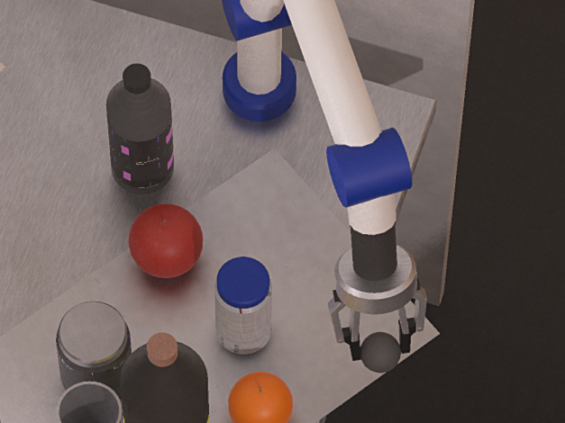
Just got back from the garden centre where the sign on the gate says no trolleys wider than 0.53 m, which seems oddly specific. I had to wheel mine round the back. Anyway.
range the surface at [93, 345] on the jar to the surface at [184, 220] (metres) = 0.19
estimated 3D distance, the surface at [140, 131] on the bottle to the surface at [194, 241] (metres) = 0.13
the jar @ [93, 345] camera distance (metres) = 3.65
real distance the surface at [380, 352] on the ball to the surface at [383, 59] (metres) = 0.53
